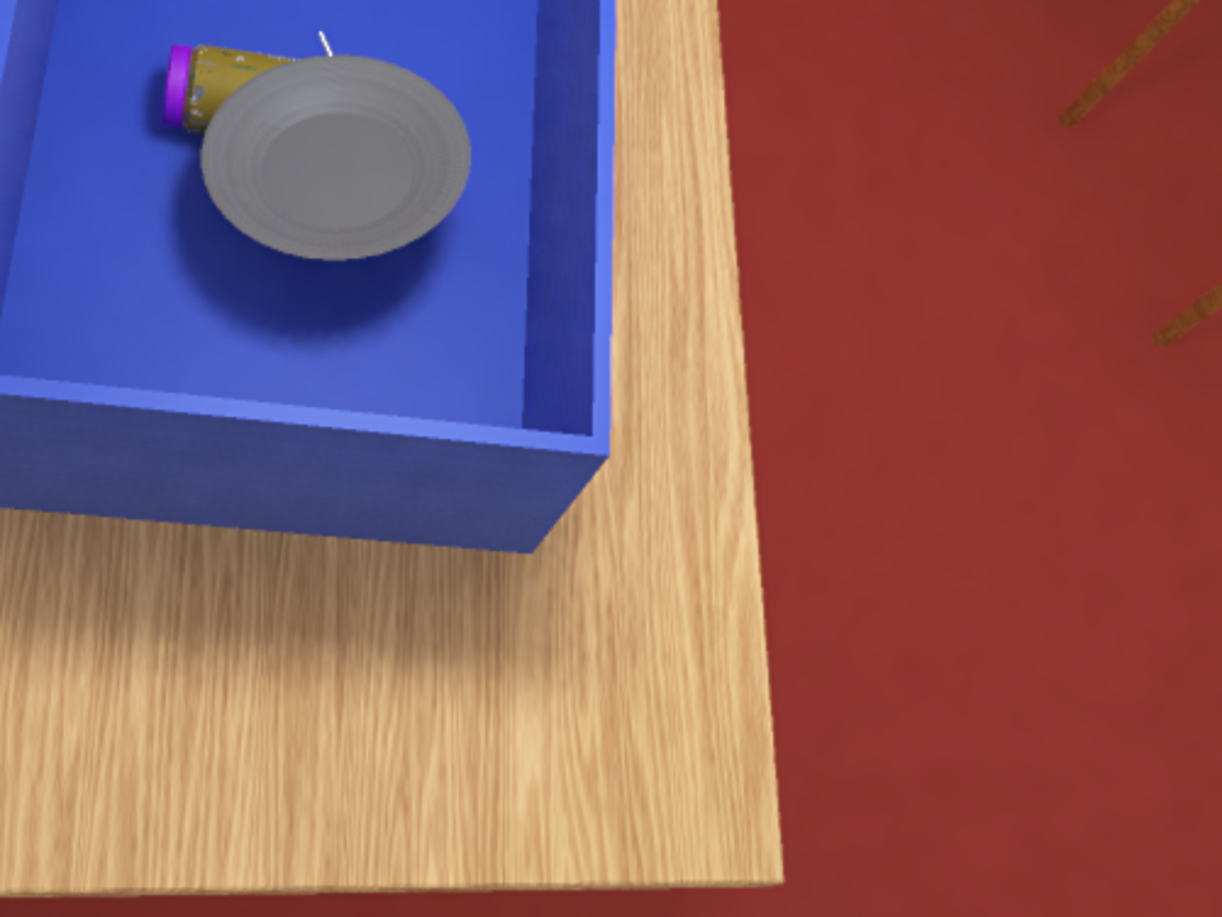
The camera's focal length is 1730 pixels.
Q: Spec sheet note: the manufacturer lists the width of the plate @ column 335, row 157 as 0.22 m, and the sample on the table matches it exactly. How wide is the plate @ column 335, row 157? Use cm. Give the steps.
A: True size = 22.0 cm, as given
Answer: 22.0 cm
